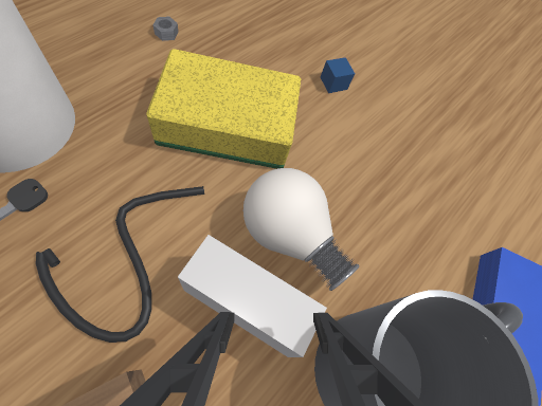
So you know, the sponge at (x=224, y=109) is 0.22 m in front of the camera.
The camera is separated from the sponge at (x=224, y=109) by 0.22 m.
